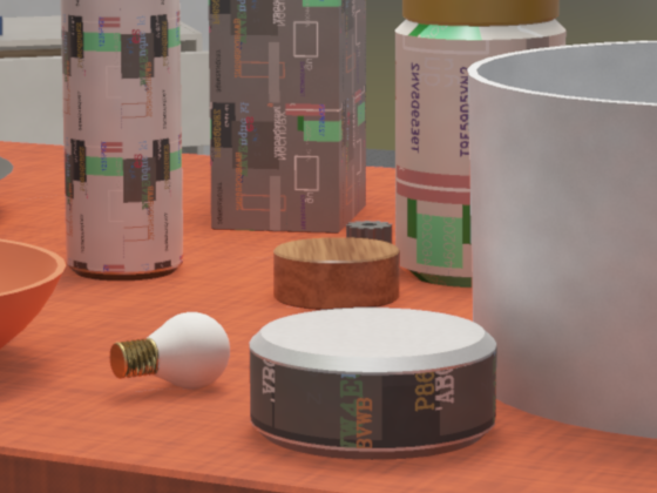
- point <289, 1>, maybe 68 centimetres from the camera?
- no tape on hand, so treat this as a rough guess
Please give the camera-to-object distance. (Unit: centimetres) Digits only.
126.4
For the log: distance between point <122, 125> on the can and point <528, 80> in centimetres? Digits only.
20.6
